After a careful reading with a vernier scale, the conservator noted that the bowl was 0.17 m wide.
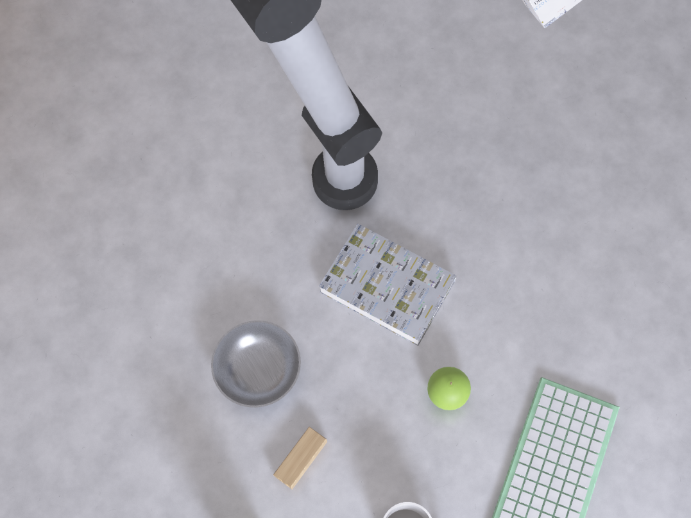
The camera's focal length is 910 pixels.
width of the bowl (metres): 0.17
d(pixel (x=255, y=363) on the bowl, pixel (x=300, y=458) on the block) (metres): 0.21
